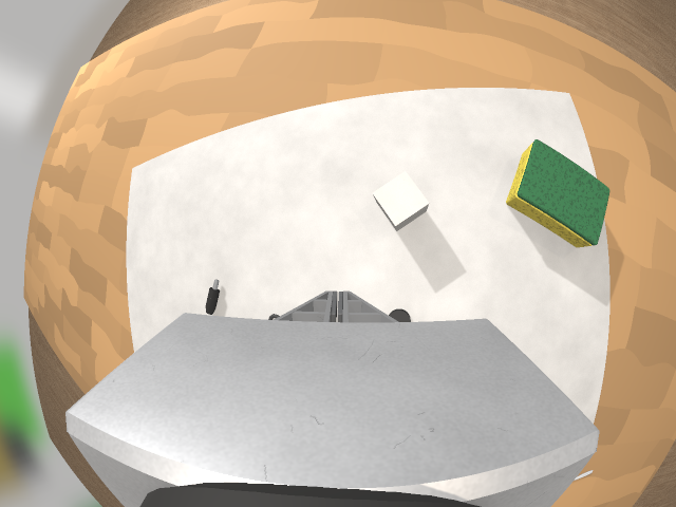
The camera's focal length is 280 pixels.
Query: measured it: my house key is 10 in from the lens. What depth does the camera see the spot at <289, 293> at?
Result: 10.4 in
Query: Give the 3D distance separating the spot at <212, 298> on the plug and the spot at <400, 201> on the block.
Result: 8.4 in
